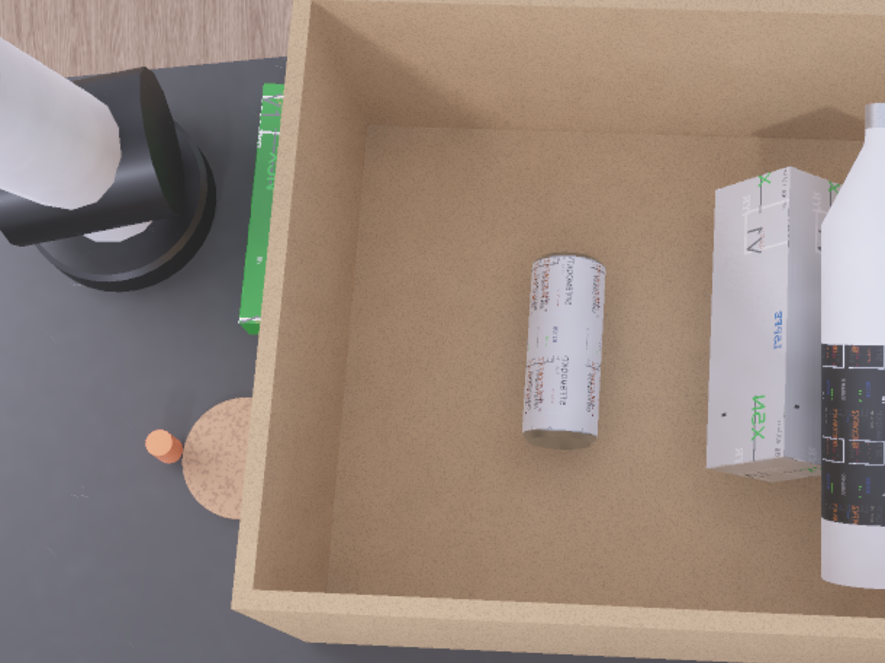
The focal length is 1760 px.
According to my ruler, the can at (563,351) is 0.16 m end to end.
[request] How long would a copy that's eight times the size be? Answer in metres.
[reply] 1.28
